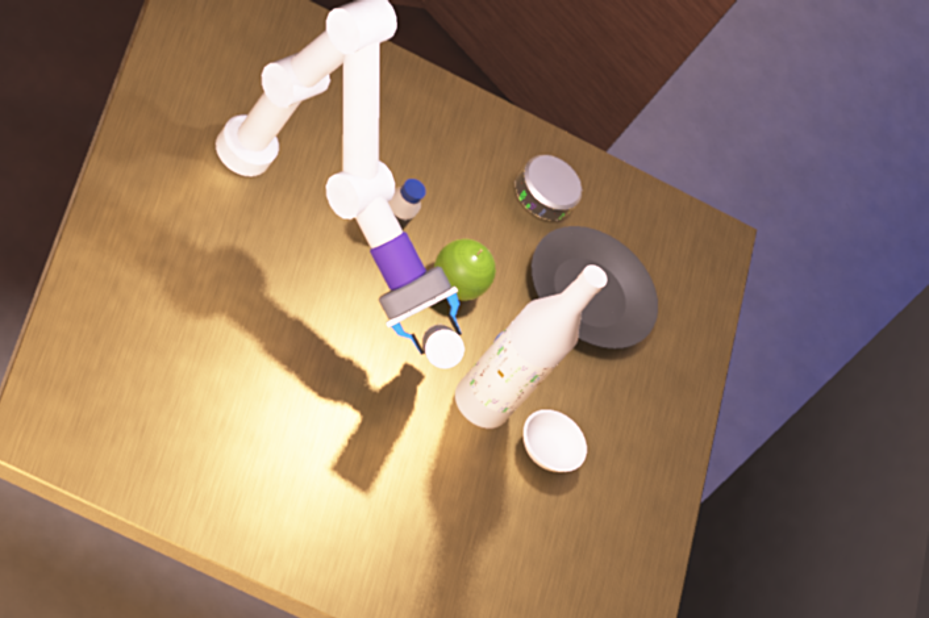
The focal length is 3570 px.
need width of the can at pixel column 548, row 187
Maybe 0.08 m.
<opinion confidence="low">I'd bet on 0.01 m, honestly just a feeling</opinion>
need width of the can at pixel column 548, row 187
Approximately 0.08 m.
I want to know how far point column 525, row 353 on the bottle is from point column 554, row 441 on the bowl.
That's roughly 0.2 m.
